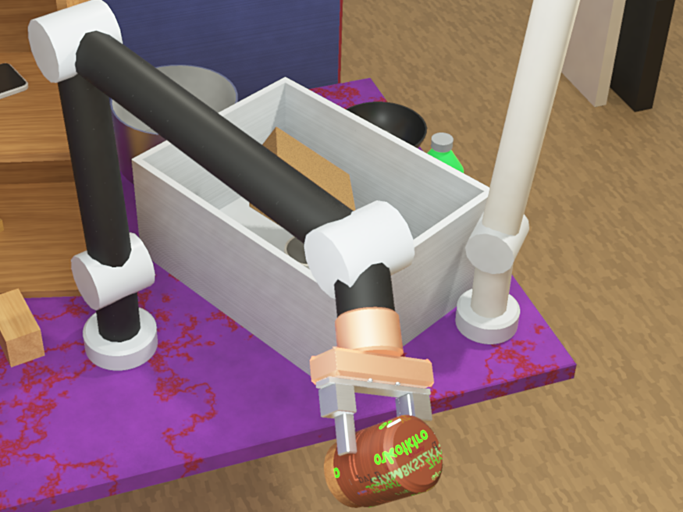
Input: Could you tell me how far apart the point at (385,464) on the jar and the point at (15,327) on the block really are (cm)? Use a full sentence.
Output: Measured in 3D, the distance from the point at (385,464) on the jar to the point at (15,327) on the block is 69.9 cm.
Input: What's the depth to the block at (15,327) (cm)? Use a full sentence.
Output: The z-distance from the camera to the block at (15,327) is 165.7 cm.
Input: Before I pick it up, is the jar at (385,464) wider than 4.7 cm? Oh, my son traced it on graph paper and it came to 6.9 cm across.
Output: yes
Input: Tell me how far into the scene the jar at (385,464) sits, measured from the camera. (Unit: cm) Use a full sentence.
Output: The z-distance from the camera to the jar at (385,464) is 111.1 cm.
